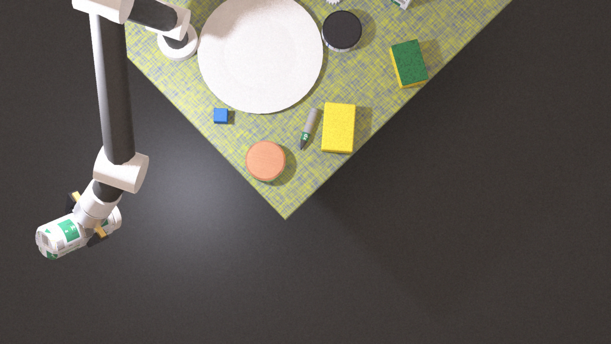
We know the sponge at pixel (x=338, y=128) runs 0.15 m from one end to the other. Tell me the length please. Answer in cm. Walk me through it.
Actual span ≈ 15.0 cm (from the question)
So the length is 15.0 cm.
